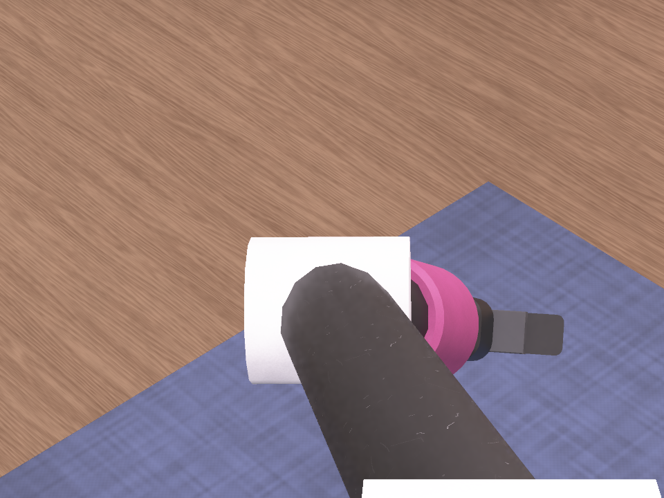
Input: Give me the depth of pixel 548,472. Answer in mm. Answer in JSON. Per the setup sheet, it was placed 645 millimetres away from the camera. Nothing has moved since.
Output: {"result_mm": 645}
